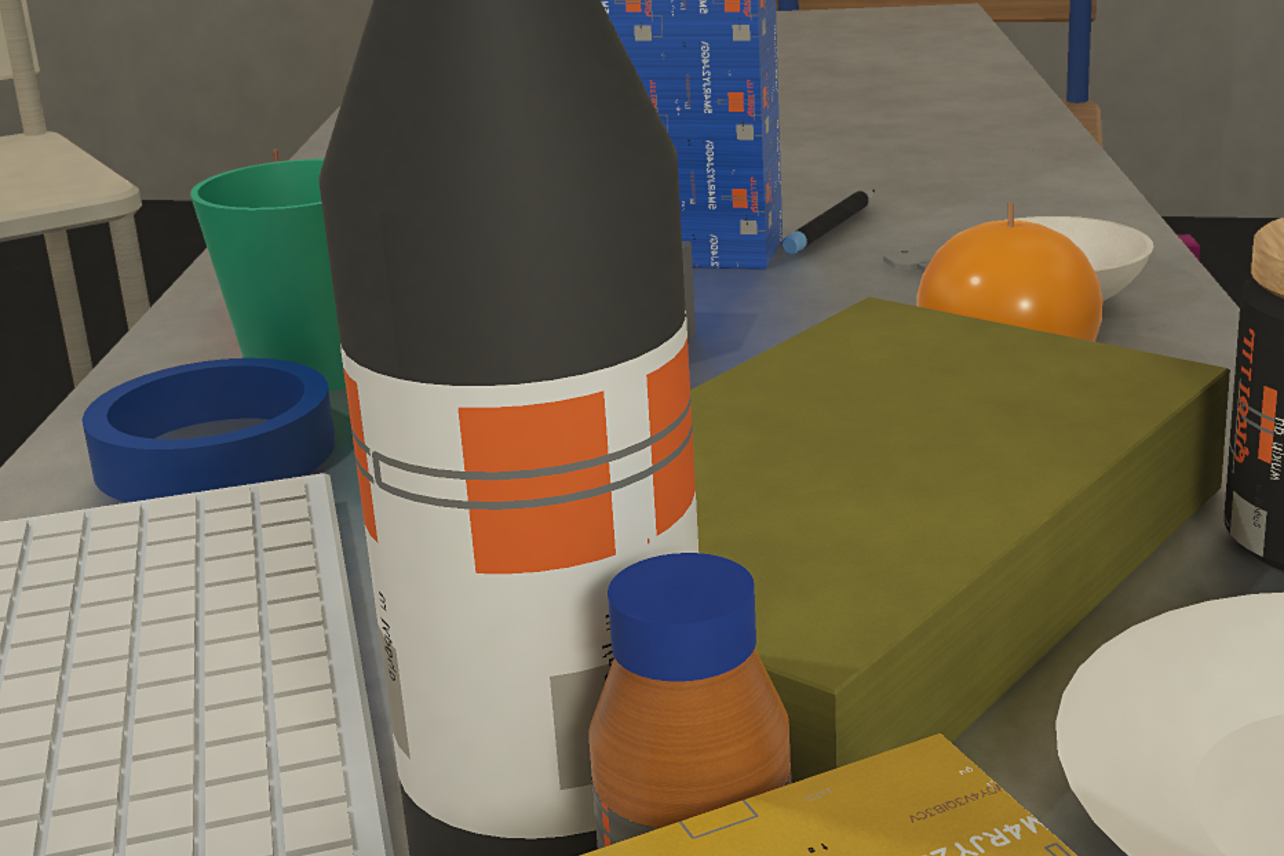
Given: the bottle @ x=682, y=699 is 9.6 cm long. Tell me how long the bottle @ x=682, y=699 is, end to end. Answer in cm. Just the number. 9.6
